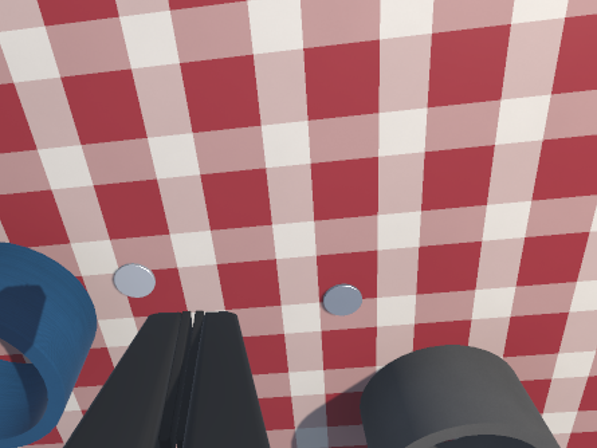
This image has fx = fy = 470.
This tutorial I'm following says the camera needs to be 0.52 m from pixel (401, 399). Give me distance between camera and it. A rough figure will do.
0.25 m.
